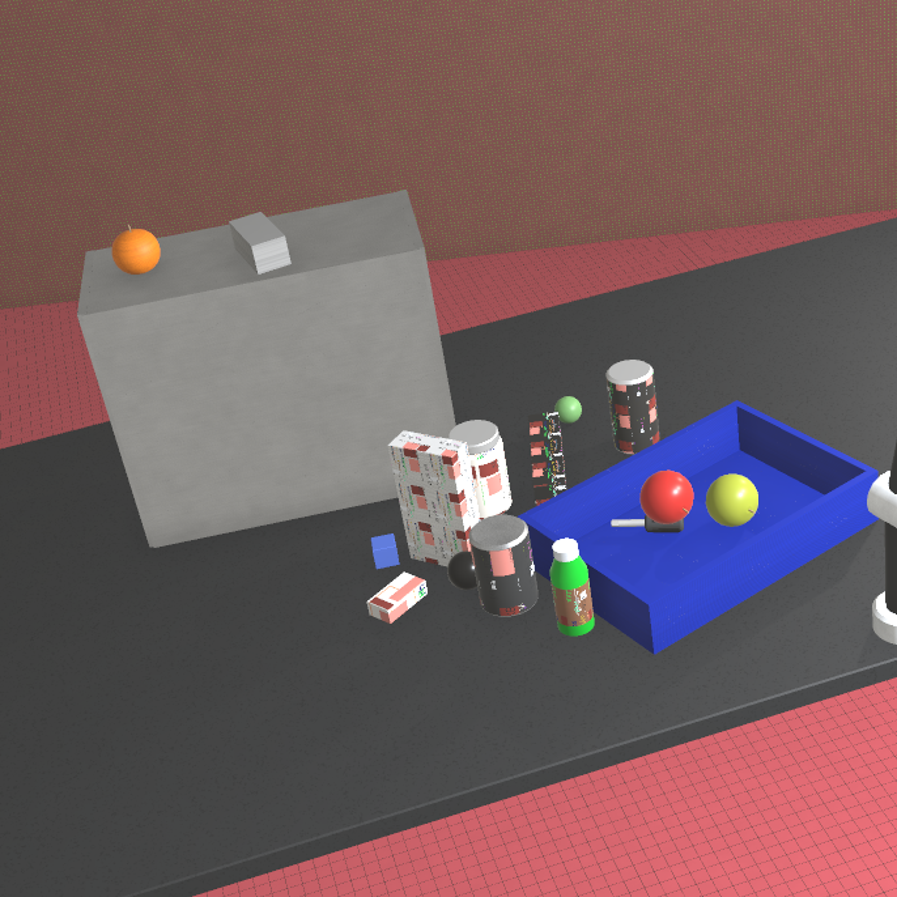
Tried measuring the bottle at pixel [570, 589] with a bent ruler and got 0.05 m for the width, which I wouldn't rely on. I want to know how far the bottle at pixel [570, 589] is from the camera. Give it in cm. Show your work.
Physical size ≈ 4.5 cm
Endpoints: (552, 589), (589, 584)
Size in the image = √((589 - 552)² + (589 - 584)²) = 37 px
Focal length ≈ 1600 px
Depth = focal length · physical size / size in the image = 1600 · 4.5 / 37 = 194.6 cm
